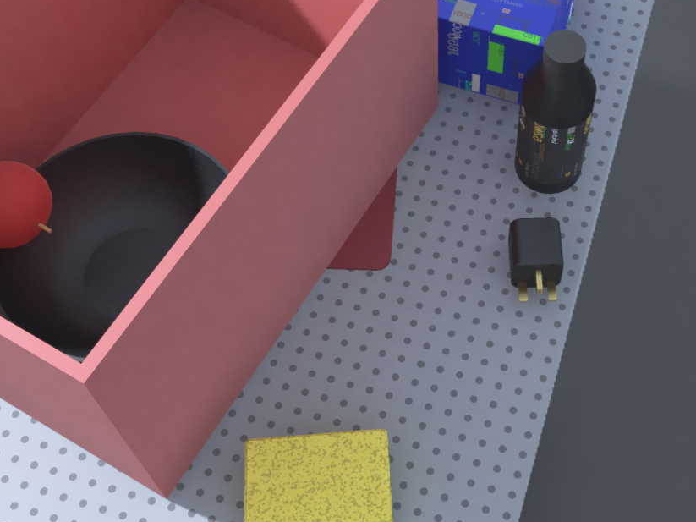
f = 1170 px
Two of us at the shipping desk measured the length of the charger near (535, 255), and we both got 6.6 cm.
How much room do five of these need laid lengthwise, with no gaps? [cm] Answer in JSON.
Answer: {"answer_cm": 33}
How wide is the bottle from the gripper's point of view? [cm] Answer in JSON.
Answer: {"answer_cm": 6.1}
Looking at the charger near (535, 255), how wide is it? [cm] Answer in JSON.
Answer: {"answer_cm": 4.7}
